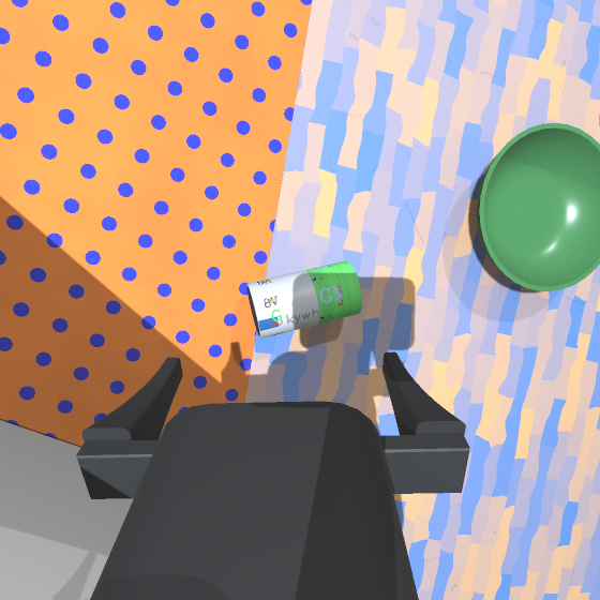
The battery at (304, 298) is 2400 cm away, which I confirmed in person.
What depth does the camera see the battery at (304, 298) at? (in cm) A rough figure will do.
Roughly 23 cm. The 2400 cm figure must have the wrong number or unit.
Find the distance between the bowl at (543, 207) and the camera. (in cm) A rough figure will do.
About 29 cm.
